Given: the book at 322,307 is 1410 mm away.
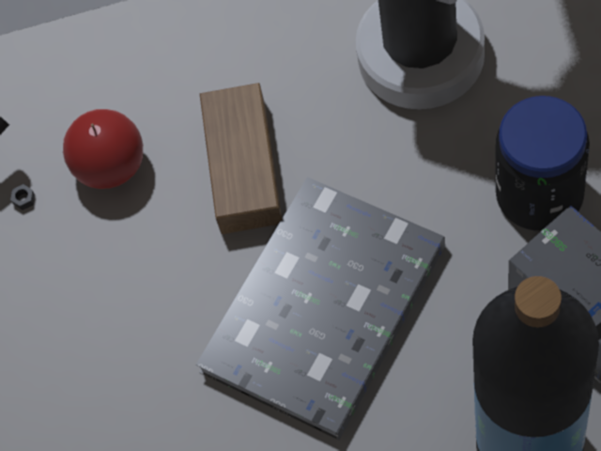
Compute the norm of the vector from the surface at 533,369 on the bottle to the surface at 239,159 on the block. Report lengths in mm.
451

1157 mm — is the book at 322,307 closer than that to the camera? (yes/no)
no

